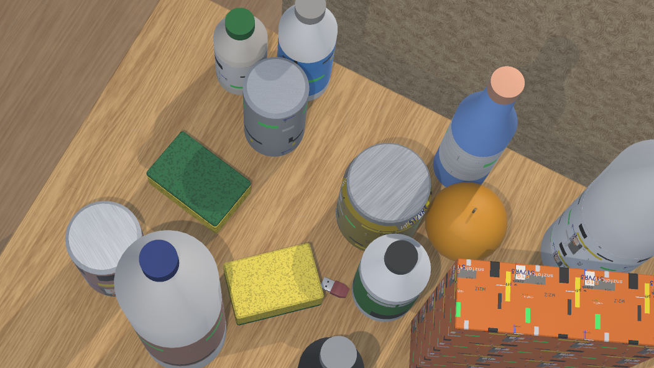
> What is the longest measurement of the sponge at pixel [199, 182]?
roughly 9.9 centimeters
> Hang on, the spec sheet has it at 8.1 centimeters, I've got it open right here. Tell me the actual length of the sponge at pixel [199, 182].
8.1 centimeters
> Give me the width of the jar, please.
roughly 7.1 centimeters
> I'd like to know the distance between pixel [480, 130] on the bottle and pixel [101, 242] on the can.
roughly 30.7 centimeters
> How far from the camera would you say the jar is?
roughly 86.4 centimeters
